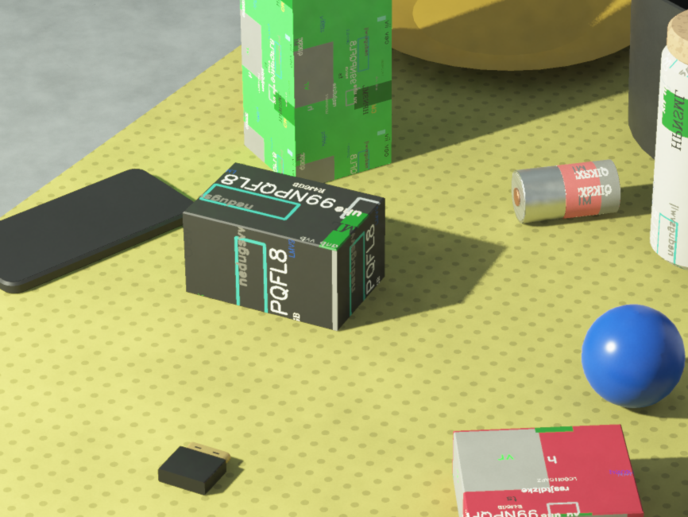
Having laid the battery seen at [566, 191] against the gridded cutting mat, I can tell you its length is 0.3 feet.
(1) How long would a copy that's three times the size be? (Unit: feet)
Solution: 0.9 feet
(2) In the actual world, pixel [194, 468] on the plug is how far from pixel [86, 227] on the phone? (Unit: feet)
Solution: 1.2 feet
